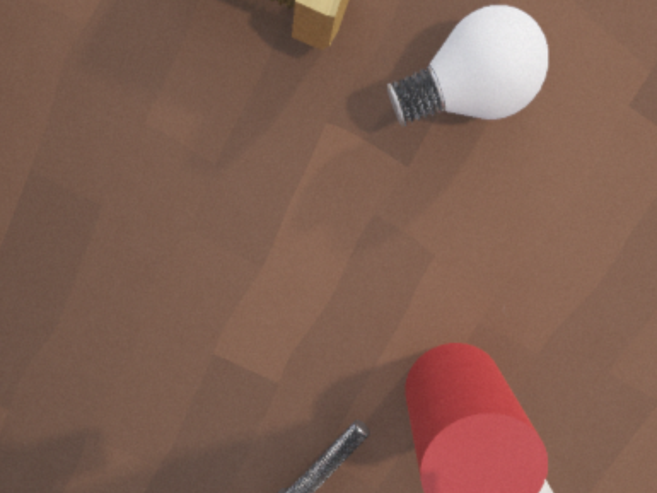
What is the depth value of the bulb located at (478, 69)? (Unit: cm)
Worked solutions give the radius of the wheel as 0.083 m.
18.5 centimeters
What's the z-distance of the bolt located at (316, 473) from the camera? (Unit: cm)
24.4 centimeters
